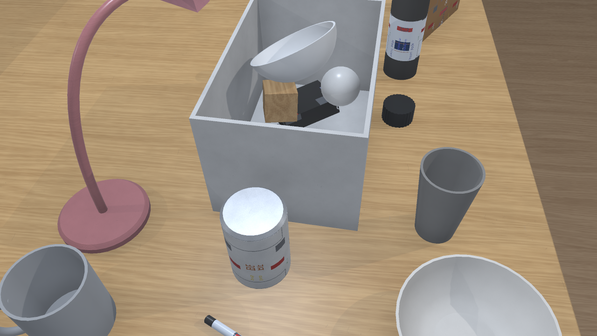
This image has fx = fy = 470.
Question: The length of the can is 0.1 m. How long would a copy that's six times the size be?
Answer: 0.6 m.

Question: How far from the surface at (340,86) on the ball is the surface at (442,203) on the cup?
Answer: 0.177 m.

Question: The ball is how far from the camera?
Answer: 0.527 m.

